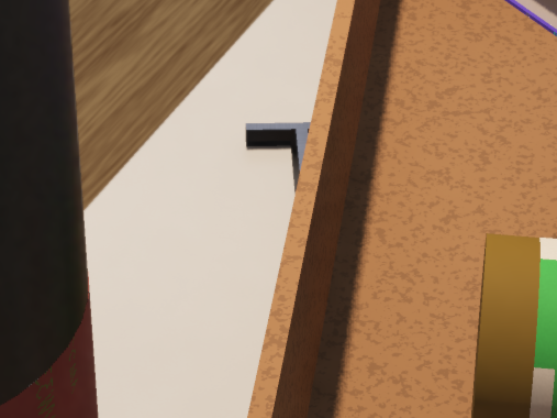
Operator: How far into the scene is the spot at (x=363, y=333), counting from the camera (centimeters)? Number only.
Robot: 58.5
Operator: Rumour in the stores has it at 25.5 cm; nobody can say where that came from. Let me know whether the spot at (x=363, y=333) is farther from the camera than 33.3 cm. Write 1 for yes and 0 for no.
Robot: 1
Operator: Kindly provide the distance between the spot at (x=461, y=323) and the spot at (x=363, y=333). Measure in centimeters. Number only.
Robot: 3.2
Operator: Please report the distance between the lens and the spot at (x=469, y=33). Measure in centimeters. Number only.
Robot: 73.7
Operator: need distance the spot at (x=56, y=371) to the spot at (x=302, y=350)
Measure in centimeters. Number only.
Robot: 18.4
